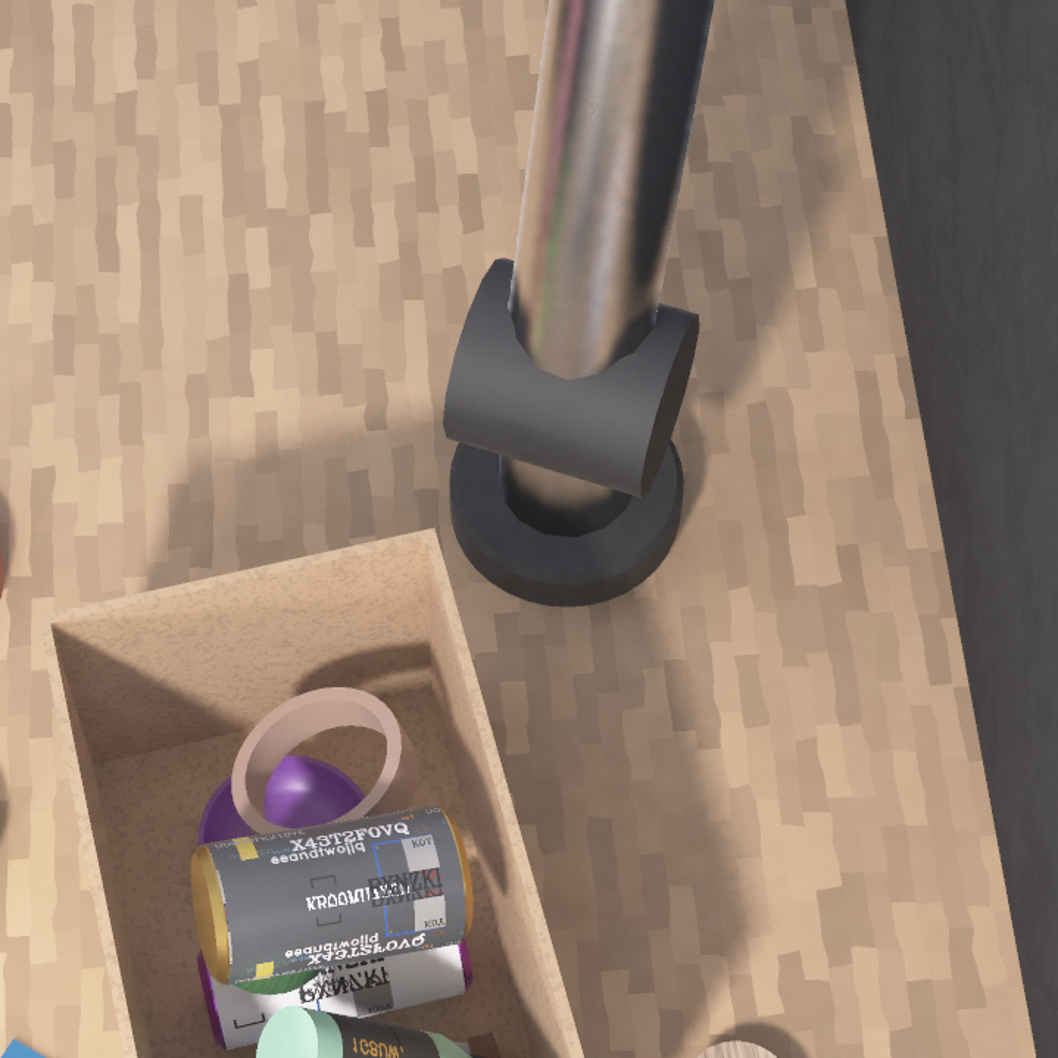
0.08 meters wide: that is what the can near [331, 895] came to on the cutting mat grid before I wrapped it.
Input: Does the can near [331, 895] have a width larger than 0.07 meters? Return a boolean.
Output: true
